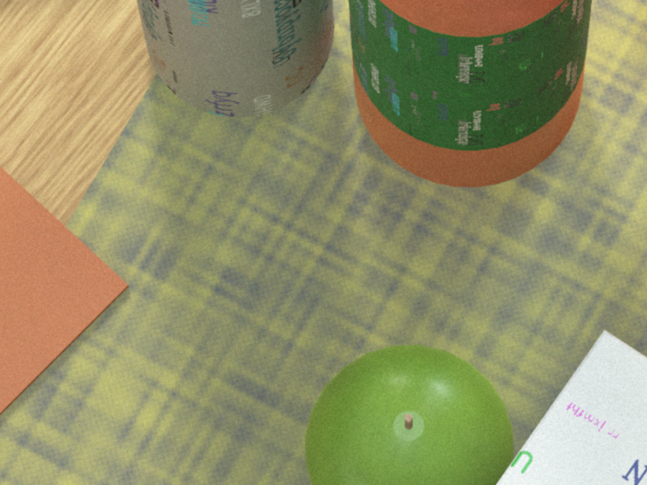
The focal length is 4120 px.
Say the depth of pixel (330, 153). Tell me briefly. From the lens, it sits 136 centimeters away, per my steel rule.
136 centimeters, as you mentioned.

